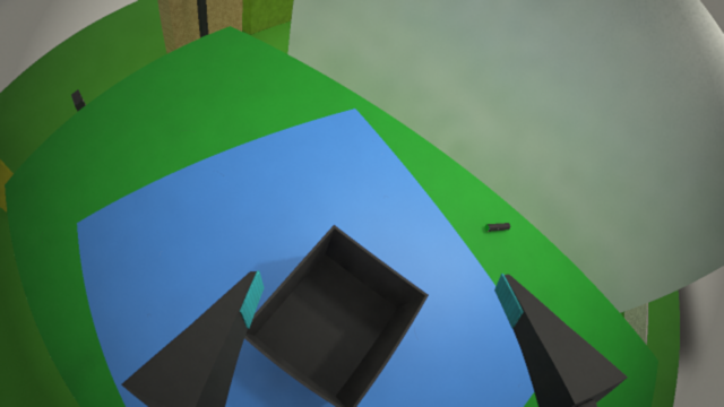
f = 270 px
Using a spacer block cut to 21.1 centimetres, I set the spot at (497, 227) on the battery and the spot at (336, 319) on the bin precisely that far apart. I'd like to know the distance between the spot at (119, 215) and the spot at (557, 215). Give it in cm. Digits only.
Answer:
71.8
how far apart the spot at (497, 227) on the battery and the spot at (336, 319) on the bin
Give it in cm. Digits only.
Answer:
21.1
